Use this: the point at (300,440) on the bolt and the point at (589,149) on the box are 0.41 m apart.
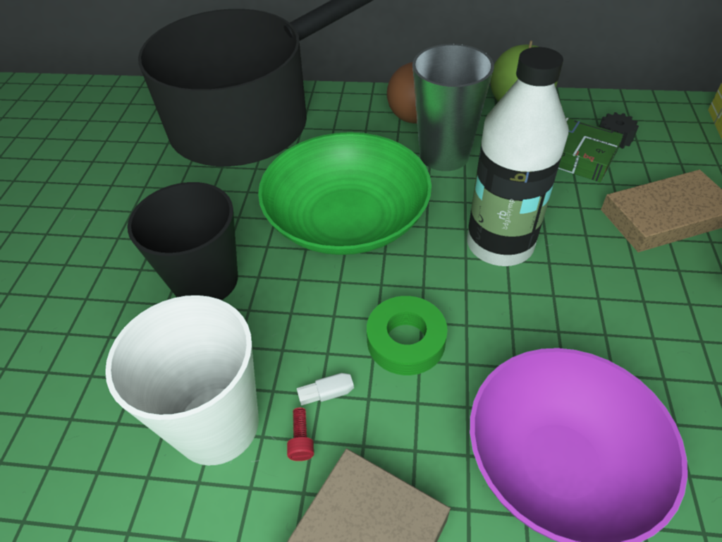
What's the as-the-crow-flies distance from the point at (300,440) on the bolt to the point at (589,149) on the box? 0.41 m
